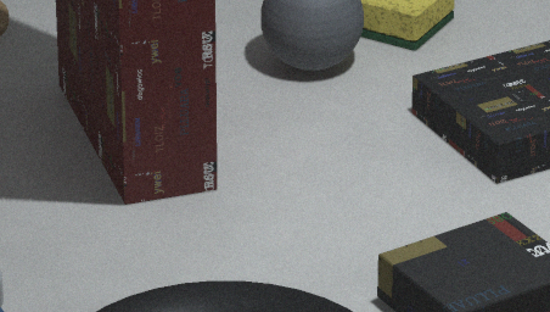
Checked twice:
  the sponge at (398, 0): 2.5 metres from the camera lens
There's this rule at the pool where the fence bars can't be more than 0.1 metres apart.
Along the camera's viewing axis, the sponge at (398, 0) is 2.5 metres out.
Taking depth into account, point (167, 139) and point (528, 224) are 0.3 metres apart.
